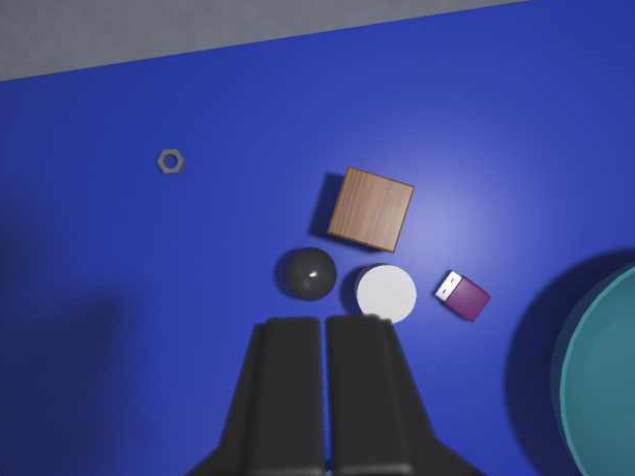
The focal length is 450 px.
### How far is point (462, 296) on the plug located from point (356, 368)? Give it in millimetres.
About 315 mm

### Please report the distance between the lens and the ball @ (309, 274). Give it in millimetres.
About 333 mm

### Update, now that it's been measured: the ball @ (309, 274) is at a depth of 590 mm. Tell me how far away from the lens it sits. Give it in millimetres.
590 mm

